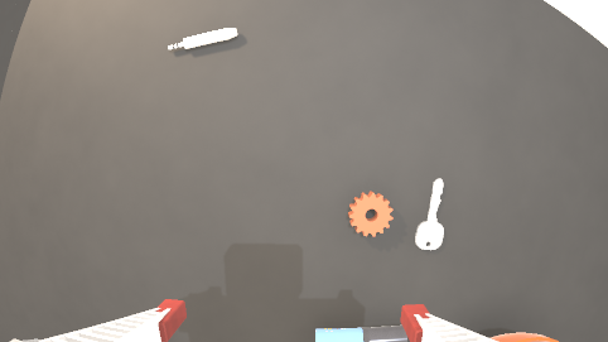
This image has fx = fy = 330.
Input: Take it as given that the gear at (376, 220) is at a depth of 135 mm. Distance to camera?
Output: 135 mm.
